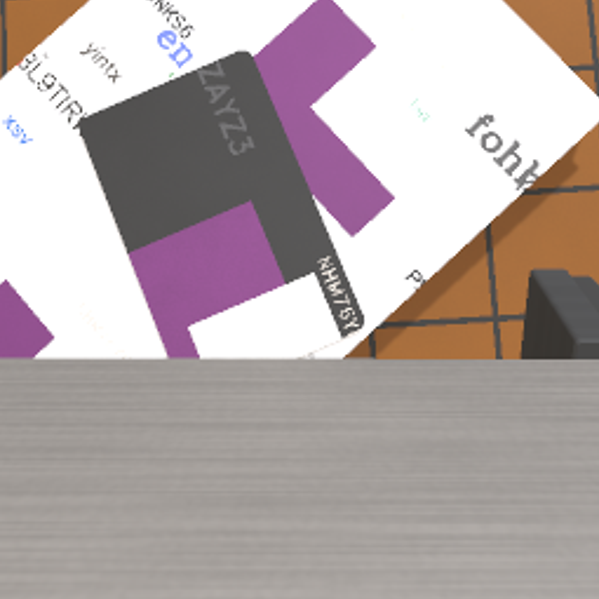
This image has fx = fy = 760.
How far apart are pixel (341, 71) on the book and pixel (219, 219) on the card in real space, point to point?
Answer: 2.1 inches
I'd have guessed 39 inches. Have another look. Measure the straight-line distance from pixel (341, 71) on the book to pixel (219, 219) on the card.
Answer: 2.1 inches
